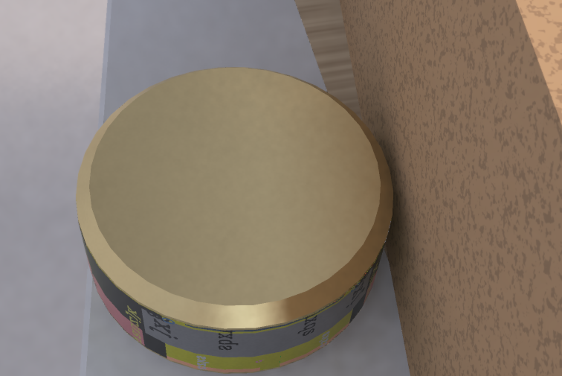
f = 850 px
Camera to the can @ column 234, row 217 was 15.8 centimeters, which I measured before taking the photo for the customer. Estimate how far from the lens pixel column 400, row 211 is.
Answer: 17.1 centimeters
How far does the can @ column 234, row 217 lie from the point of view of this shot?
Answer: 15.8 centimeters
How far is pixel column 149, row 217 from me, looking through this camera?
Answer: 15.7 centimeters
